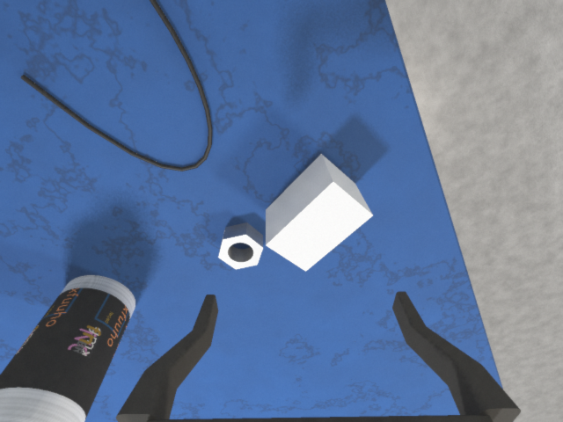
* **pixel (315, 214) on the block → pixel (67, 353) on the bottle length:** 19.8 cm
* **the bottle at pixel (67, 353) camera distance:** 21.2 cm
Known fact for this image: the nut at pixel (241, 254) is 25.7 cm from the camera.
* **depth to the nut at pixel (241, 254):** 25.7 cm
